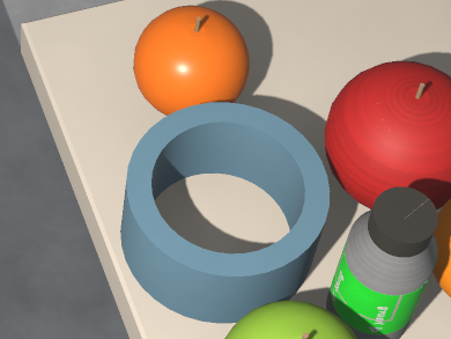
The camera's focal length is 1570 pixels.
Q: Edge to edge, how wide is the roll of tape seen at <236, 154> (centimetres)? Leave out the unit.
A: 9.8
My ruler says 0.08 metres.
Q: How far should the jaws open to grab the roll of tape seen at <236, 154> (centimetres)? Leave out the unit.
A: 8
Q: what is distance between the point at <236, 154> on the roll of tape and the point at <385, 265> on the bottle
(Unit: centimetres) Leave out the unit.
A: 10
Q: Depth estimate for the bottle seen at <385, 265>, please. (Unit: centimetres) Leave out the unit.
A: 59.1
